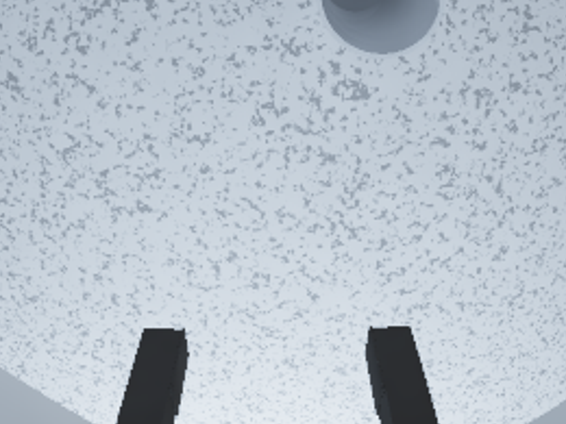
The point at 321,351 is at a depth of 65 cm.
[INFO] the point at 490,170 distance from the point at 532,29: 16 cm
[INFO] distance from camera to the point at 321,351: 65 cm
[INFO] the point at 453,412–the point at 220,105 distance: 61 cm
